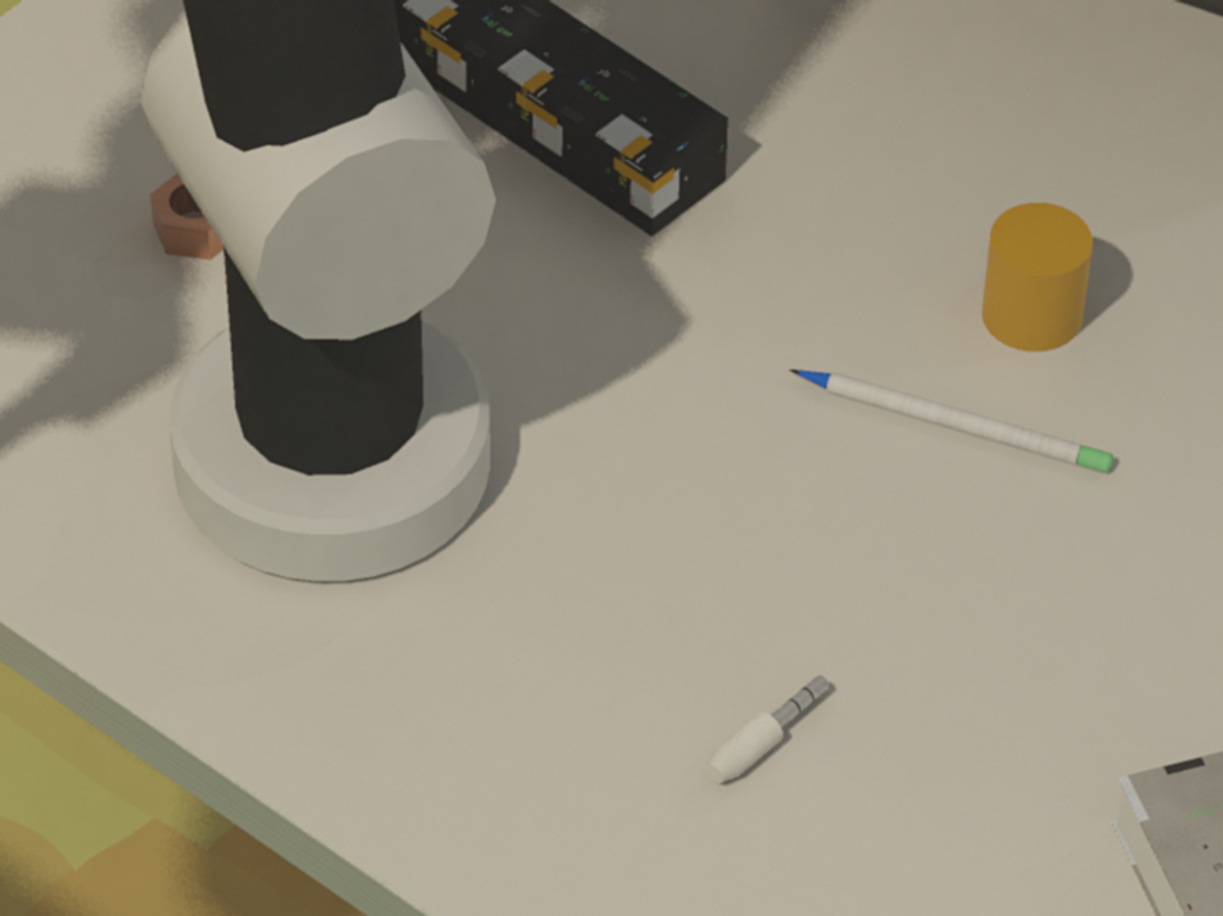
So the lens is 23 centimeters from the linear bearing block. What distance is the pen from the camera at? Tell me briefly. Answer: Estimated at 179 centimeters.
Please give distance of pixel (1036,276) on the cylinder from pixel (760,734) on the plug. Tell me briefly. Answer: Estimated: 23 centimeters.
